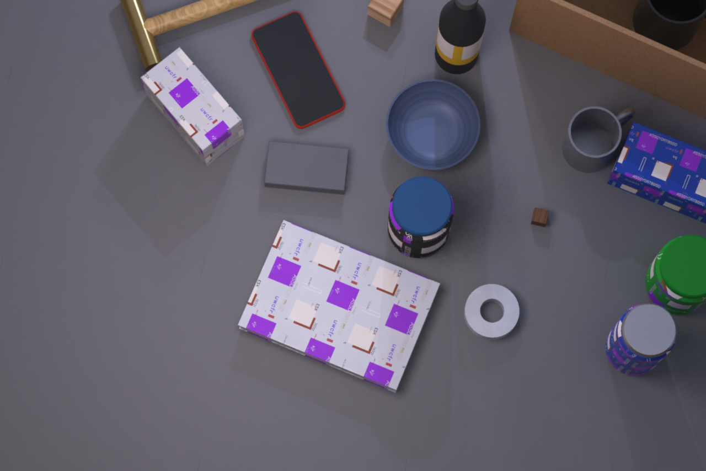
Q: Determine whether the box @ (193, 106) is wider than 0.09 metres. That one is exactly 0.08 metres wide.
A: No.
